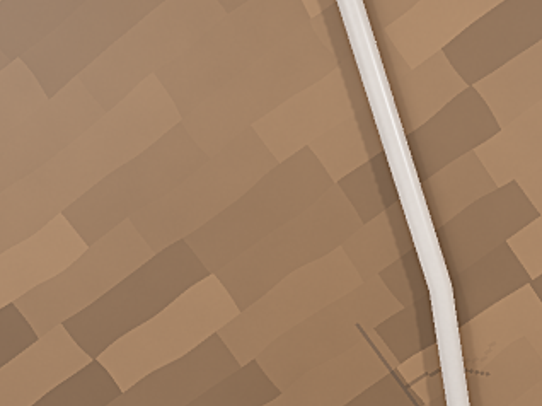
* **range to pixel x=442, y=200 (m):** 0.13
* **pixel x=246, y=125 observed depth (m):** 0.134
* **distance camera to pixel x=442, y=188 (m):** 0.13
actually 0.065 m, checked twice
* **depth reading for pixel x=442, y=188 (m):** 0.065
